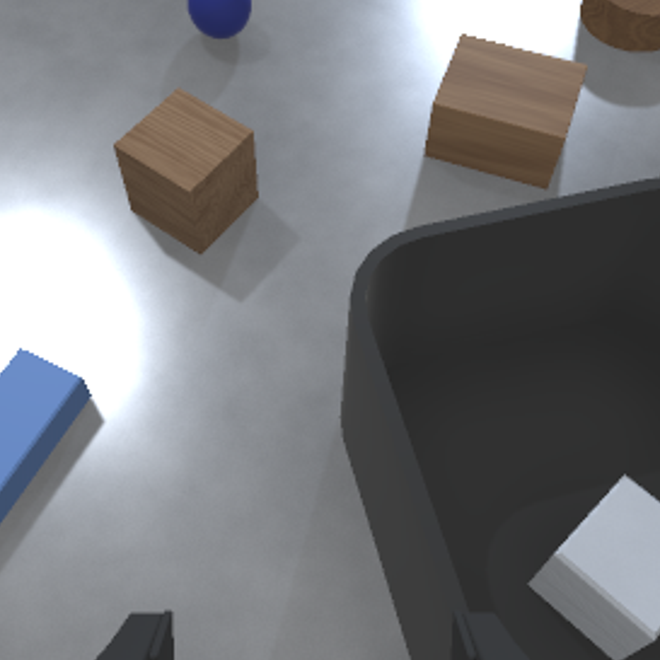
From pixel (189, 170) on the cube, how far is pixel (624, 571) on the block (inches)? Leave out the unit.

8.9

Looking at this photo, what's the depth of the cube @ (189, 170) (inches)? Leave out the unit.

14.1

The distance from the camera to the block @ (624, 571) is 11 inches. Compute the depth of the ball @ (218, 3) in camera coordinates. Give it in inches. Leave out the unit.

17.7

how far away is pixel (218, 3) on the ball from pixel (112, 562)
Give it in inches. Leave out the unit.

11.2

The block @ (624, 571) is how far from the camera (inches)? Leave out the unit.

11

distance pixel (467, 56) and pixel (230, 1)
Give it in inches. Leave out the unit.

4.9

